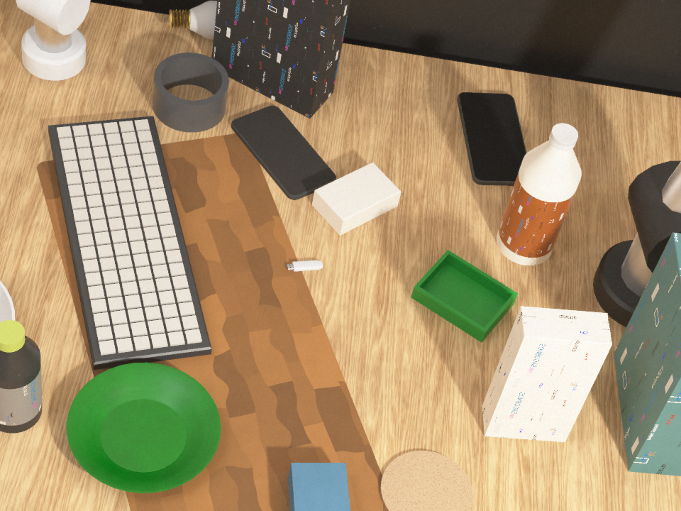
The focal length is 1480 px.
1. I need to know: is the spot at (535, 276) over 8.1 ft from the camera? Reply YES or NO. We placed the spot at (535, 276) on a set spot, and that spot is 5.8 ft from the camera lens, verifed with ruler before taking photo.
NO.
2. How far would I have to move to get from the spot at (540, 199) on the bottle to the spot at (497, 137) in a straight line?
0.7 ft.
